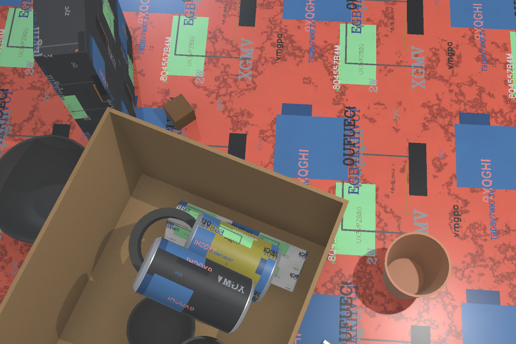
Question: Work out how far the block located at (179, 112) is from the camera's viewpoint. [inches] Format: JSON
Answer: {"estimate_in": 38.8}

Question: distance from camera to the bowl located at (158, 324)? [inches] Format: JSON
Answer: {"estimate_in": 35.8}

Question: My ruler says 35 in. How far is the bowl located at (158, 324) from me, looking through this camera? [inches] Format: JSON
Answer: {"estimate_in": 35}

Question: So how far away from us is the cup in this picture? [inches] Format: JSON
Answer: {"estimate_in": 36}

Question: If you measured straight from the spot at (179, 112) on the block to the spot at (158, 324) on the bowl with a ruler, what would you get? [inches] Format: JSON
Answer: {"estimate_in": 11.8}

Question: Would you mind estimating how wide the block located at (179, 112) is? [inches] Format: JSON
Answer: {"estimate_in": 1.4}

